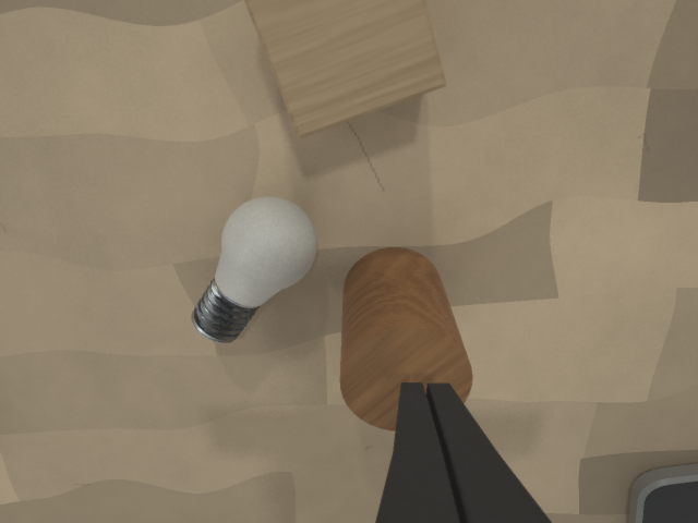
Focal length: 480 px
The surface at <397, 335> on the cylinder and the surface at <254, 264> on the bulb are 1.7 inches apart.
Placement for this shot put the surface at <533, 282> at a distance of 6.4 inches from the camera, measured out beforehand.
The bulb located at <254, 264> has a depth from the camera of 5.1 inches.
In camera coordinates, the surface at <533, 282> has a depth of 6.4 inches.
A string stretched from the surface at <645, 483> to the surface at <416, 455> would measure 6.9 inches.
